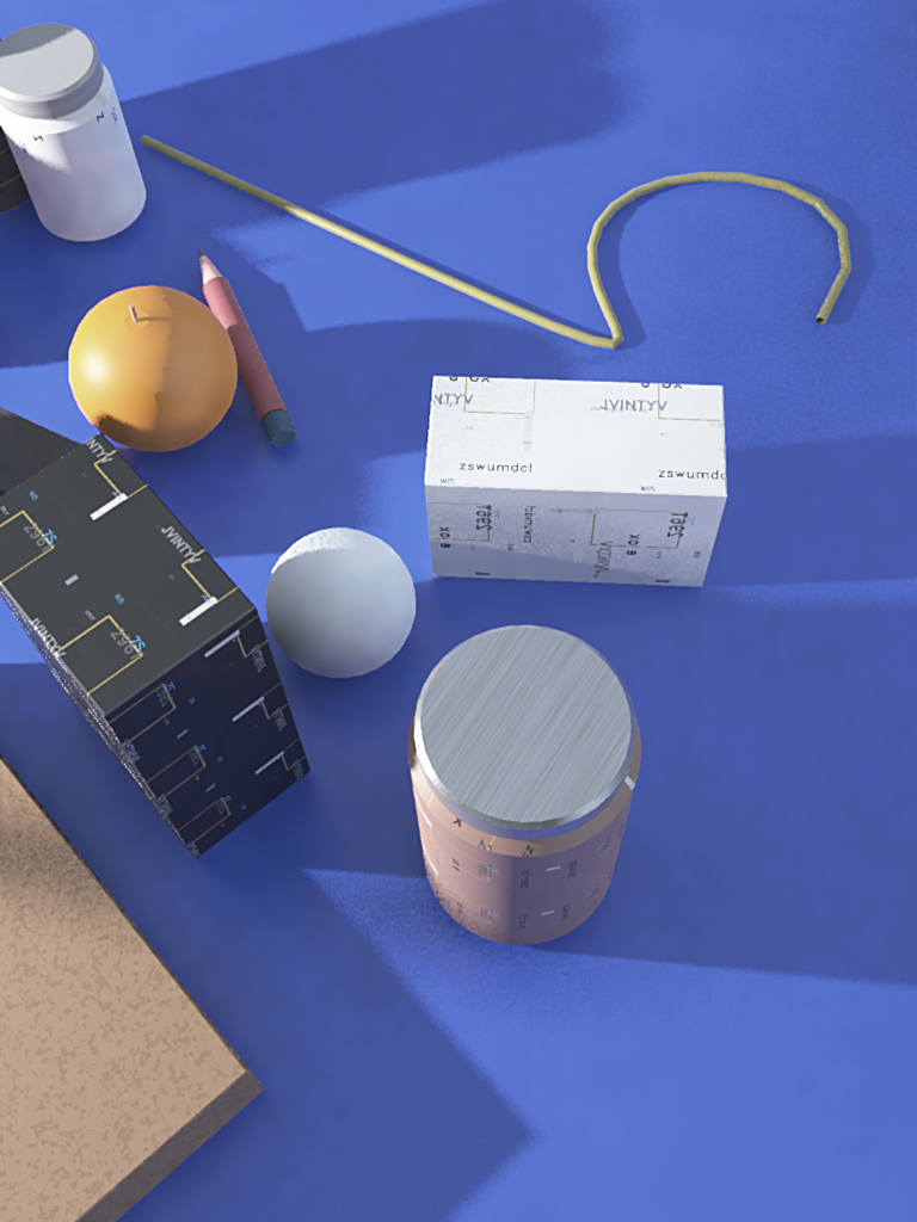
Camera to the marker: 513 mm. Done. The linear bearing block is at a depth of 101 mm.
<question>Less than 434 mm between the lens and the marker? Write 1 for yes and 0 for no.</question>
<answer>0</answer>
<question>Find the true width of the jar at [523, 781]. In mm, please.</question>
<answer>57 mm</answer>
